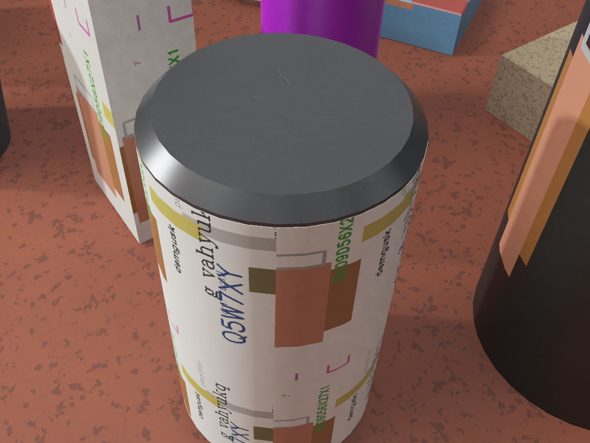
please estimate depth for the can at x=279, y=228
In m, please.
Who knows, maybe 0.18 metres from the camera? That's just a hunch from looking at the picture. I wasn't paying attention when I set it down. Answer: The can at x=279, y=228 sits about 0.127 metres away.
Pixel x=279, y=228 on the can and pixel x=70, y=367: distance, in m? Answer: About 0.143 metres.
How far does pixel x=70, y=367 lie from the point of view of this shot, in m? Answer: The depth is 0.236 metres.
